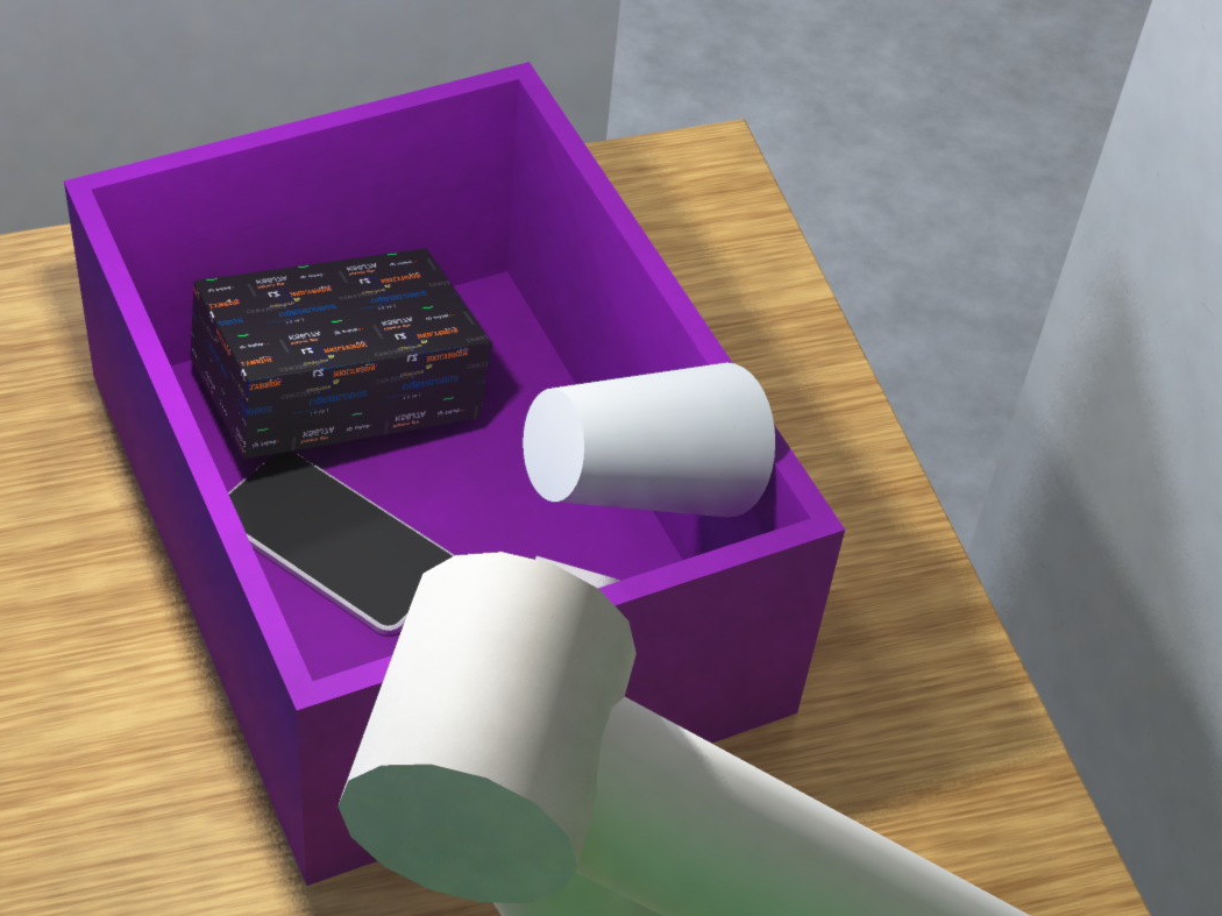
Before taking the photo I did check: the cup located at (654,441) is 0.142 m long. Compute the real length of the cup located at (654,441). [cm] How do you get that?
Physical size = 14.2 cm (given)
So the length is 14.2 cm.
